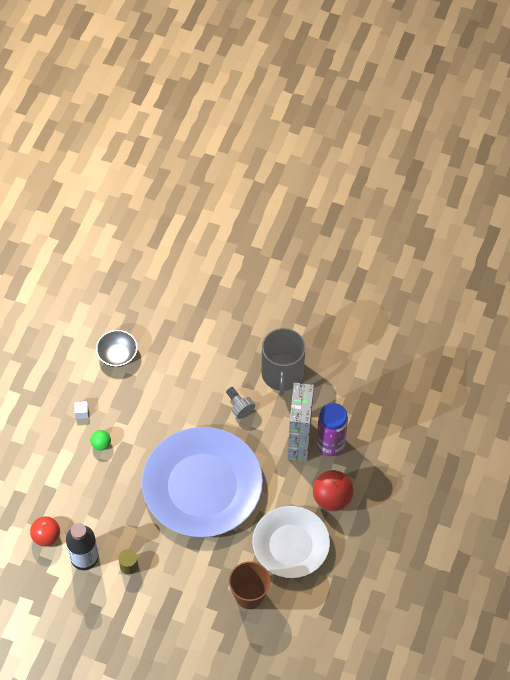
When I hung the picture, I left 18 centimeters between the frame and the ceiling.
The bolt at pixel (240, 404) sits 331 centimeters from the camera.
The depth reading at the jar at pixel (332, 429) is 320 centimeters.
